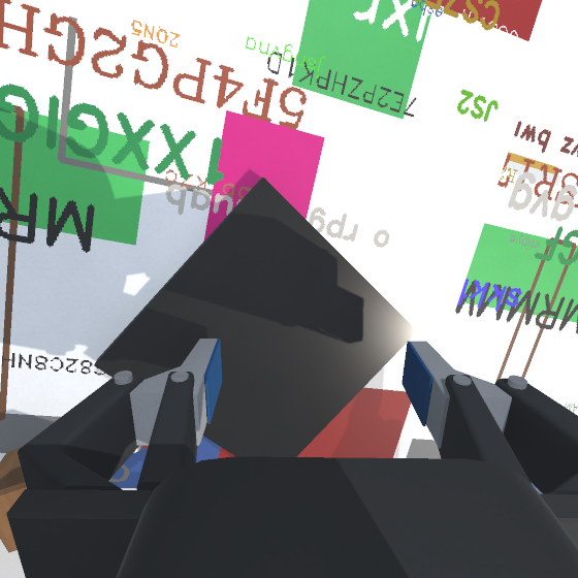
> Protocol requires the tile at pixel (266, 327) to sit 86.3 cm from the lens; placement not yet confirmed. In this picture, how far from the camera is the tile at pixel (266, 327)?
14.1 cm
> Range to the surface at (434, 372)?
11.4 cm
